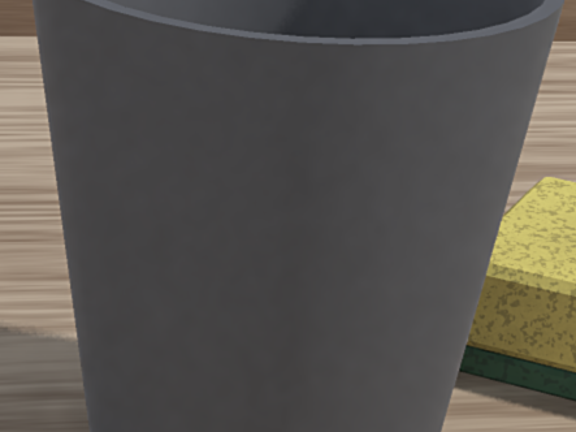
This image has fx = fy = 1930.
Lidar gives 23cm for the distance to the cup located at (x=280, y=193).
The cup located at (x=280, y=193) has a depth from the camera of 23cm.
